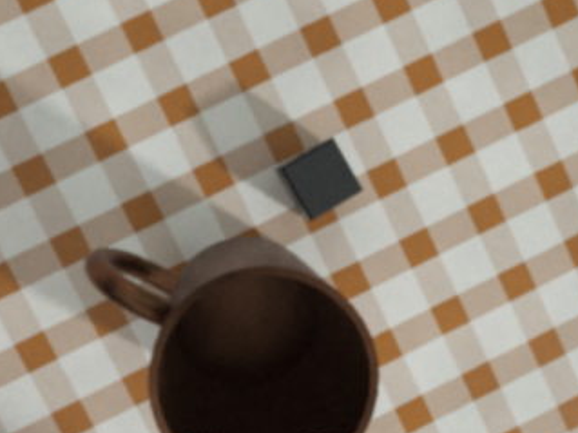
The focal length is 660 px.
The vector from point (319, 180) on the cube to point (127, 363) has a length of 12.9 cm.
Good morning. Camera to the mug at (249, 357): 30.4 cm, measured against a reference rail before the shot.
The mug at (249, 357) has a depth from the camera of 30.4 cm.
